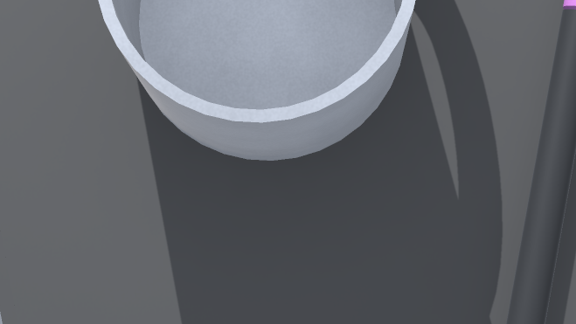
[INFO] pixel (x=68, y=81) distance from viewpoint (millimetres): 544
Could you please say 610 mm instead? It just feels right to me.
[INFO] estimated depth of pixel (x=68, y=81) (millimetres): 544
